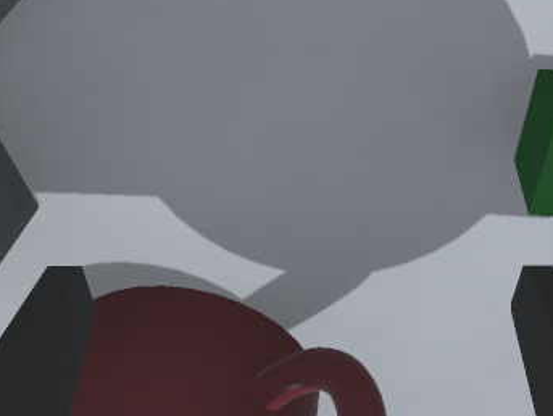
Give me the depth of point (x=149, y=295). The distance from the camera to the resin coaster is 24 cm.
It's about 17.3 cm away.
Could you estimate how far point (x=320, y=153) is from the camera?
The depth is 14.3 cm.
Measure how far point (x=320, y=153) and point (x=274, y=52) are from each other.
approx 2.5 cm
